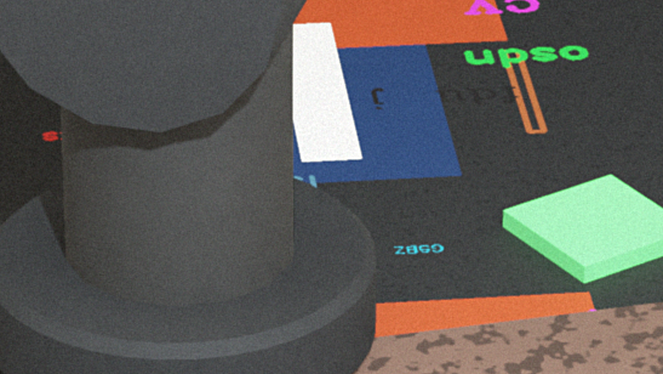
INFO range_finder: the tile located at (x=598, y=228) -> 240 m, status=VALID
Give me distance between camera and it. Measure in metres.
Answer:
It looks closer to 1.39 m, so I'd double-check that 240 m.
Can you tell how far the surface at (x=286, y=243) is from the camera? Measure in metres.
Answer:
1.3 m
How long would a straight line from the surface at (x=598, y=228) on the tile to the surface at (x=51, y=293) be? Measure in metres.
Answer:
0.22 m
